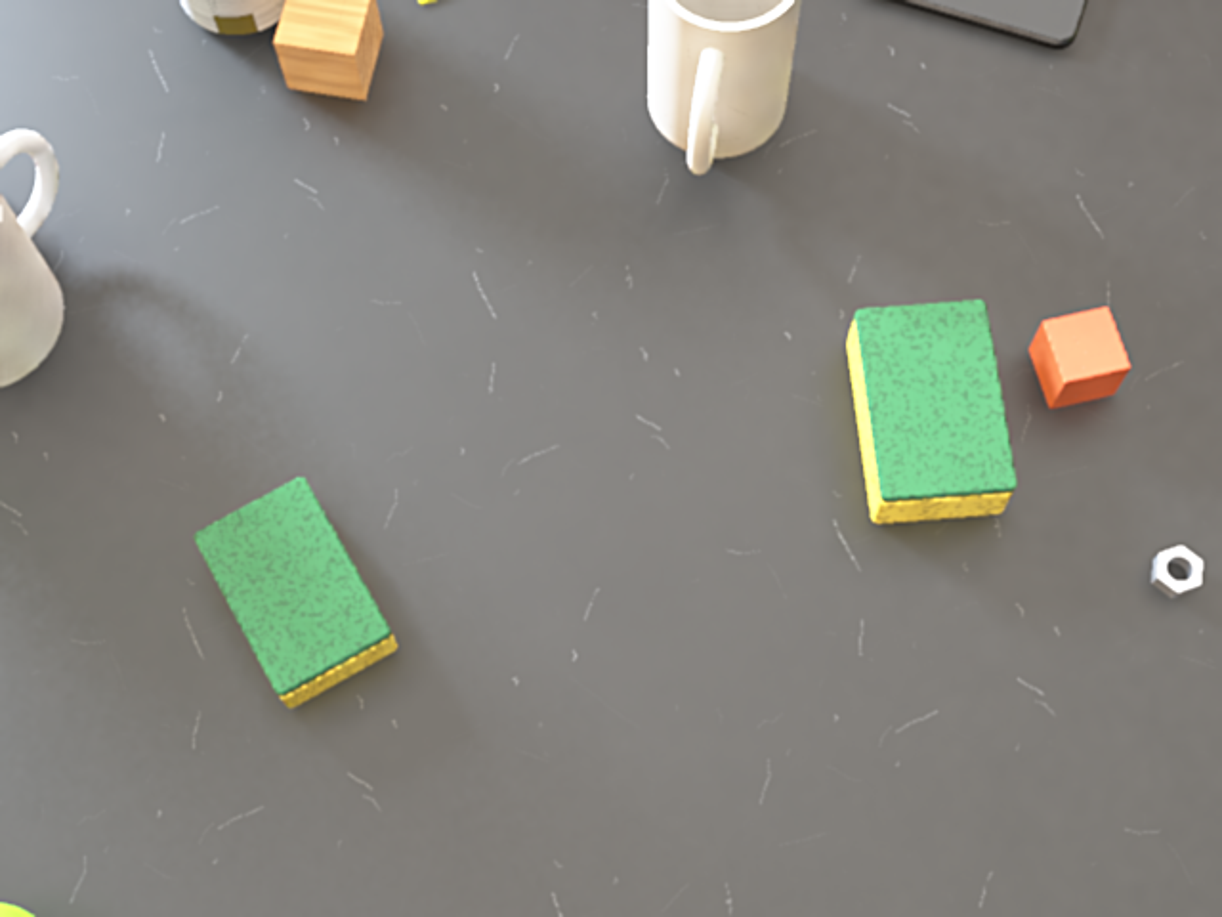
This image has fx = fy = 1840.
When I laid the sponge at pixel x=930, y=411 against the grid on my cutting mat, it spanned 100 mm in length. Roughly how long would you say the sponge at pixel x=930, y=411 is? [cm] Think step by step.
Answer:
Real size = 10.0 cm, as given
So the length is 10.0 cm.
